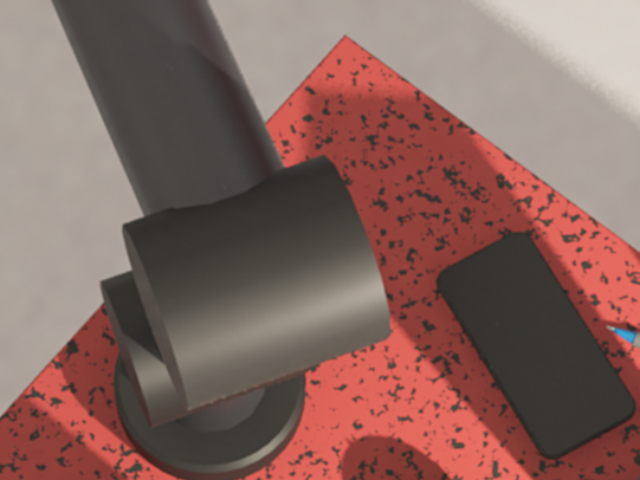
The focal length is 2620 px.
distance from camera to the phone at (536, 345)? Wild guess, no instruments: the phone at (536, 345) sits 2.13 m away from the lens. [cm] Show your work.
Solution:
True span: about 7.6 cm
Opposite edges: (489, 373), (581, 316)
Span in the image = sqrt((581 - 489)^2 + (373 - 316)^2) = 108 px
Distance = focal length * true span / span in the image = 2620 * 7.6 / 108 = 184.4 cm
